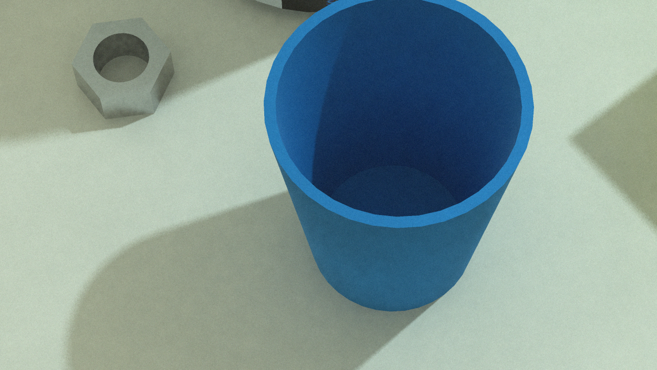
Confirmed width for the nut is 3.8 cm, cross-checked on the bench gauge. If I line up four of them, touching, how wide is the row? 15.2 cm.
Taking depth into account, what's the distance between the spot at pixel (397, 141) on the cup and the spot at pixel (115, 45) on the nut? 12.1 cm.
